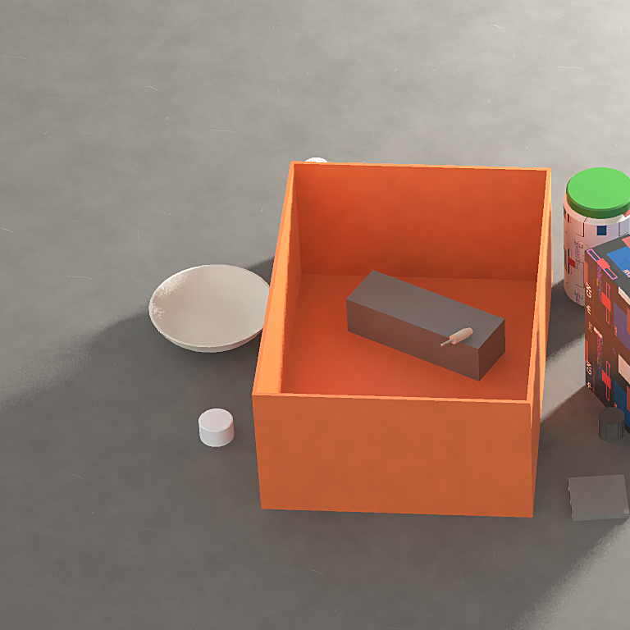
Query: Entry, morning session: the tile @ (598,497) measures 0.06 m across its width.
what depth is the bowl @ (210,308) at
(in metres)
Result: 4.46
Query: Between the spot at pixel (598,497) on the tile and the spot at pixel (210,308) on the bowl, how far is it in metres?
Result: 0.54
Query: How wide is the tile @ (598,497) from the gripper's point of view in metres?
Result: 0.06
